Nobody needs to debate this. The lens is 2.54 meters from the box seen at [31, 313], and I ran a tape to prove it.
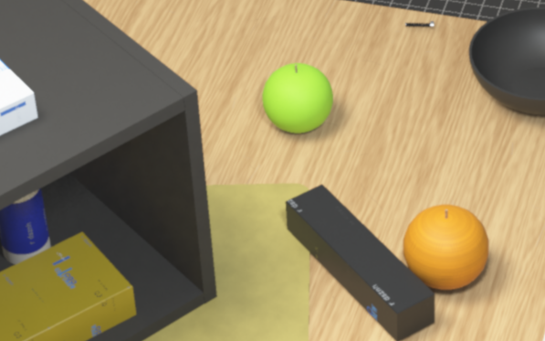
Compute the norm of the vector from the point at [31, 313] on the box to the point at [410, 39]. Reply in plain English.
From the point at [31, 313] on the box to the point at [410, 39] it is 0.84 meters.
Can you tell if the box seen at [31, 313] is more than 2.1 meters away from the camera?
yes
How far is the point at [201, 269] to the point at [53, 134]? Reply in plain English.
Straight-line distance, the point at [201, 269] to the point at [53, 134]: 0.34 meters.
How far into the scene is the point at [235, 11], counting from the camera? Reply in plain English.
The distance from the camera to the point at [235, 11] is 3.14 meters.
